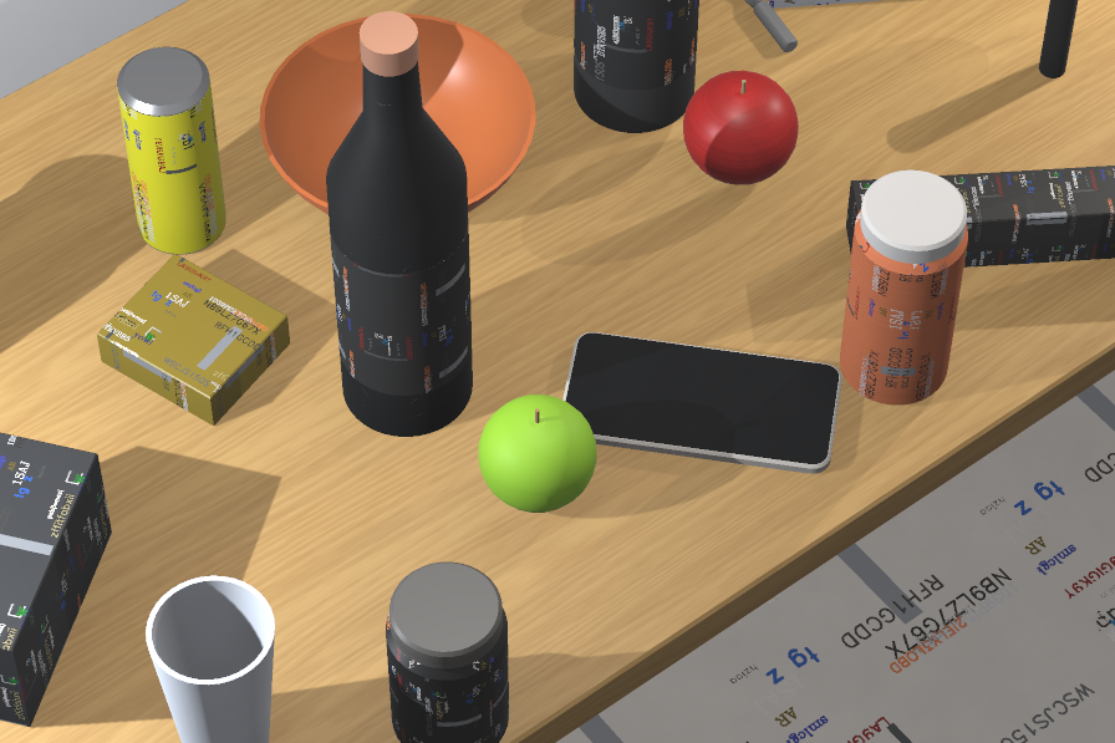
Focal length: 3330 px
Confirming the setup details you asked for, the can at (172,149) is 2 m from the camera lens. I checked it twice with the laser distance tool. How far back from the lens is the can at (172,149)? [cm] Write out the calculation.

Depth ≈ 200.0 cm (as stated)
There's nothing to calculate: the depth is 200.0 cm.
